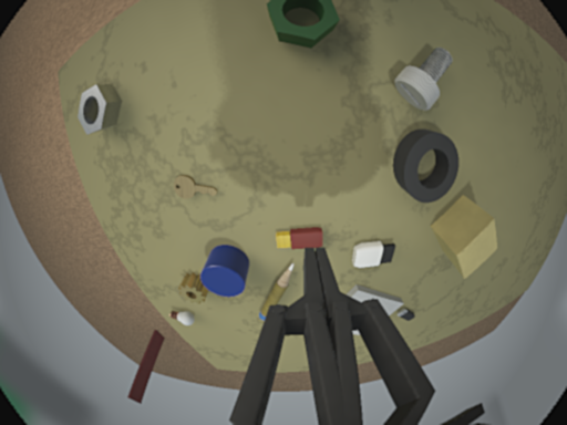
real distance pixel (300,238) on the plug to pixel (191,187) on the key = 9.8 cm.
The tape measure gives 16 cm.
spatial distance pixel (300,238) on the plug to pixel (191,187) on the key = 16 cm.
